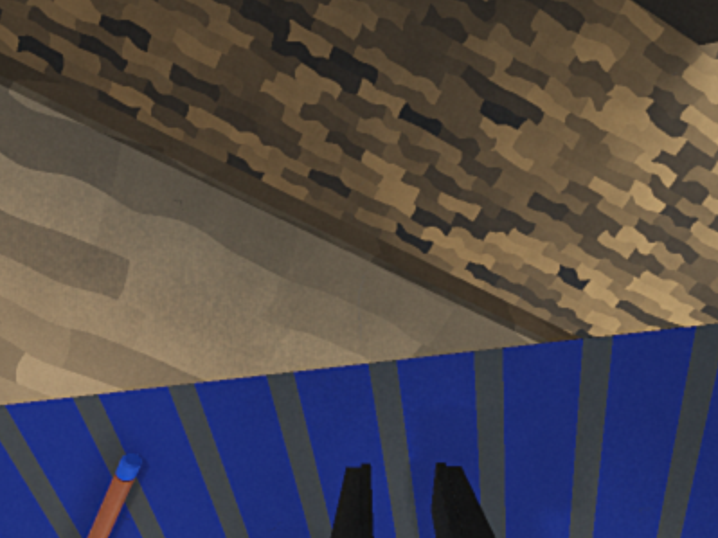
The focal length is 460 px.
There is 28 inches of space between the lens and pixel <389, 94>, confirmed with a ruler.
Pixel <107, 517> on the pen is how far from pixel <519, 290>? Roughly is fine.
Roughly 29 inches
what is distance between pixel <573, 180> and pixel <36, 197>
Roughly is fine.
Roughly 30 inches
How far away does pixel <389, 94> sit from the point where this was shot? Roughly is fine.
28 inches
